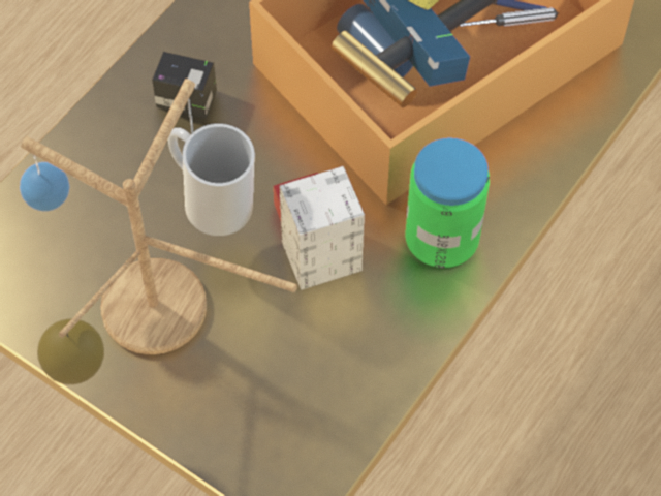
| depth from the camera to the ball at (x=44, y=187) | 1.59 metres |
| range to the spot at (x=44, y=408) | 2.56 metres |
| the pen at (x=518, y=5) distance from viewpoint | 1.95 metres |
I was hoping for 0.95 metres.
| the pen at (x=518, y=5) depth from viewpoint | 1.95 metres |
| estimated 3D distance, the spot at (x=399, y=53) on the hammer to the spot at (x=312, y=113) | 0.14 metres |
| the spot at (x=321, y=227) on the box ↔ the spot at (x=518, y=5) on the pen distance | 0.48 metres |
